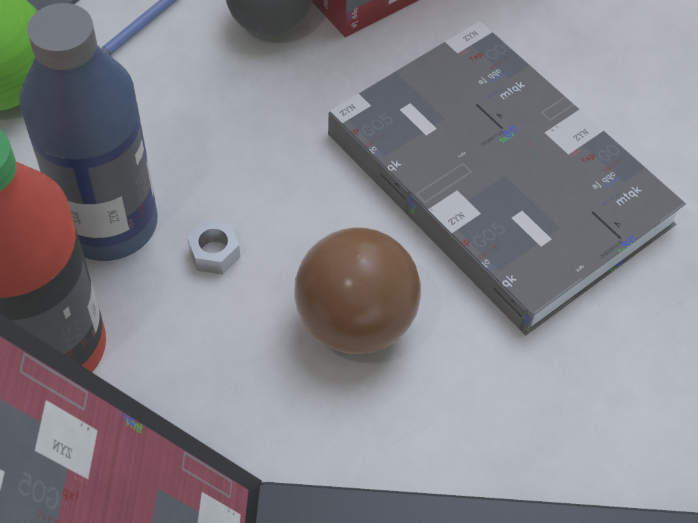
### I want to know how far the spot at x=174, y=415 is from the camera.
Around 624mm.

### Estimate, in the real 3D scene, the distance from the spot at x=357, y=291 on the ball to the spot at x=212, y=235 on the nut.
Around 118mm.

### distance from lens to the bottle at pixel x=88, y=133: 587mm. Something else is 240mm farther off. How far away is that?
827mm.

